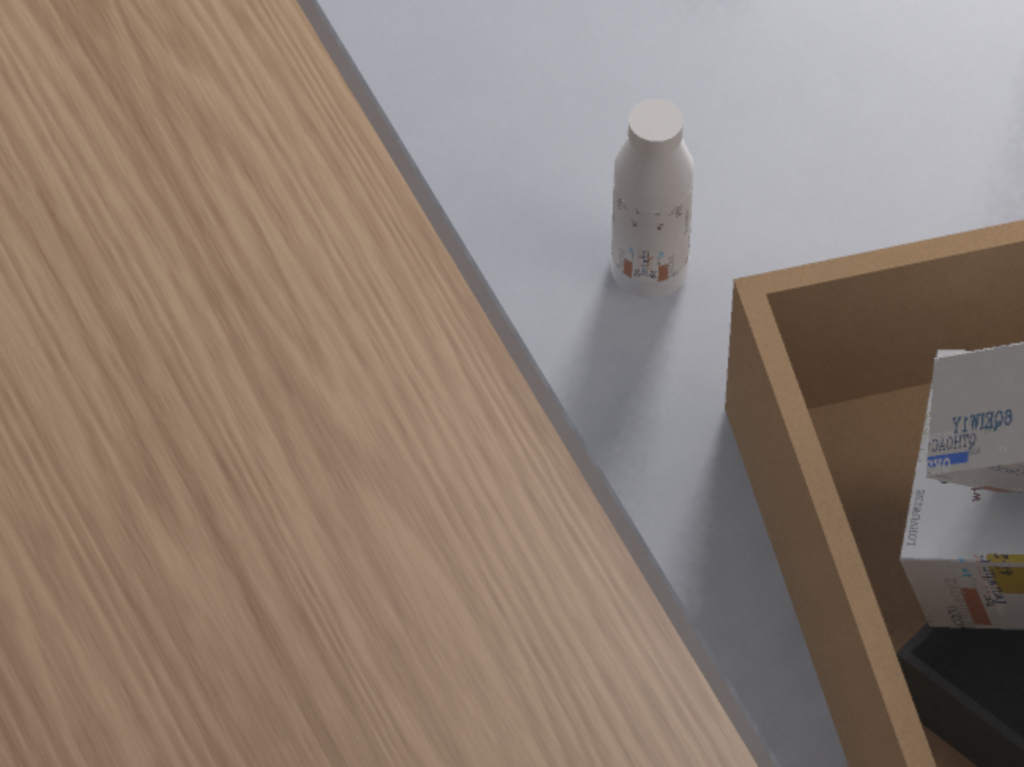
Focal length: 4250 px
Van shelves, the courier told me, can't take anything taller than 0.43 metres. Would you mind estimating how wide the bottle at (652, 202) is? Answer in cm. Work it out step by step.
Depth ≈ 235.0 cm
Opposite edges: (613, 197), (690, 199)
Apparent size = √((690 - 613)² + (199 - 197)²) = 77 px
True size = depth · apparent size / focal length = 235.0 · 77 / 4250 = 4.3 cm
